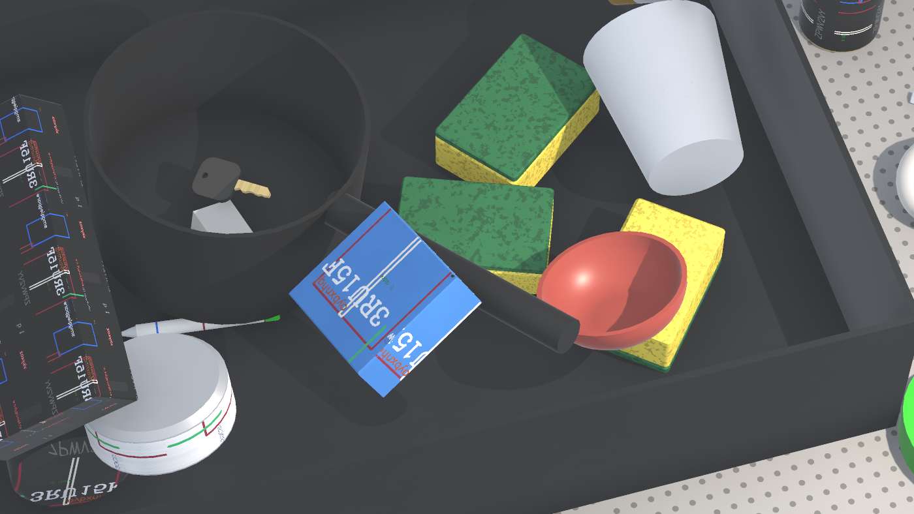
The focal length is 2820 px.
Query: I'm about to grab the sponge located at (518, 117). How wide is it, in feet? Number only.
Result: 0.2
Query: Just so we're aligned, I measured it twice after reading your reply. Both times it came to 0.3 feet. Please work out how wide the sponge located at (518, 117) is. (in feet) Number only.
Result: 0.3
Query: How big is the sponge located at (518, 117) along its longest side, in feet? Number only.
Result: 0.4
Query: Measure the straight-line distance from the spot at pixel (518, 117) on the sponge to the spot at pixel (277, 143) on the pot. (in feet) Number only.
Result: 0.7
